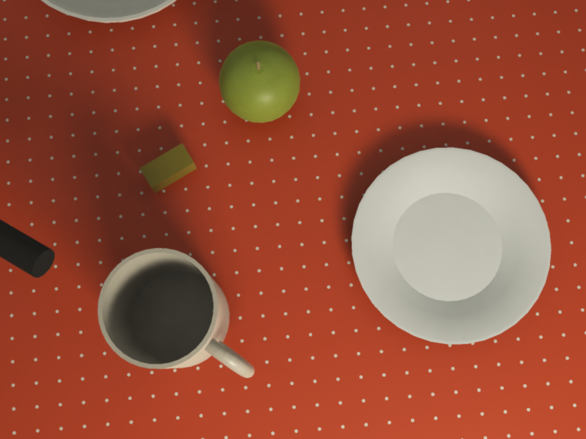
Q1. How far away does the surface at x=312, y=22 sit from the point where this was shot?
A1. That's 68.6 cm.

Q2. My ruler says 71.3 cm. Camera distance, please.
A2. From what you told me, 71.3 cm.

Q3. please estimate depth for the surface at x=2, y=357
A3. It's 65.5 cm away.

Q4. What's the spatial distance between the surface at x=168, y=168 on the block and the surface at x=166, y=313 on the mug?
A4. I get 12.4 cm.

